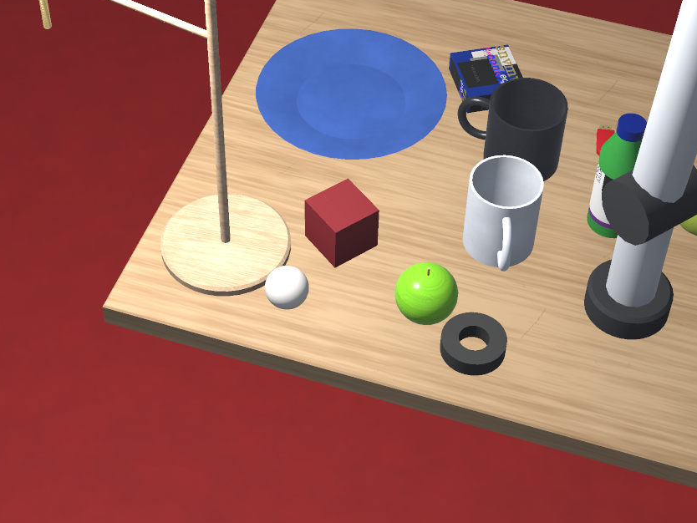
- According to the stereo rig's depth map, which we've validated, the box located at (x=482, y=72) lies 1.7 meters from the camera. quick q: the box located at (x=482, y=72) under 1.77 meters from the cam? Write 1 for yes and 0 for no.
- 1
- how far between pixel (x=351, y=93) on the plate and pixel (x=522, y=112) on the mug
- 0.2 meters
